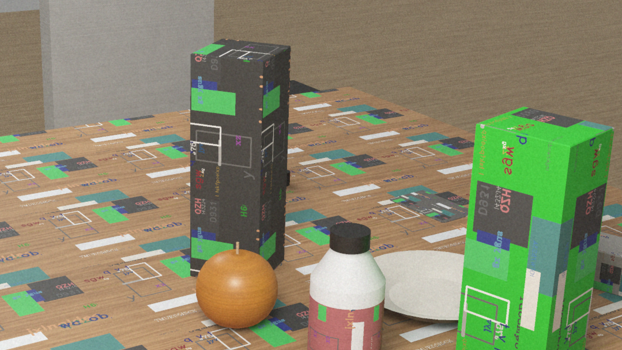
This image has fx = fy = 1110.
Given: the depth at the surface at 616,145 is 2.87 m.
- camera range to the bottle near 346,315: 0.63 m.
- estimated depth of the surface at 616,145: 2.87 m.
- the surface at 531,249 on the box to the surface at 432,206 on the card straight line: 0.33 m.
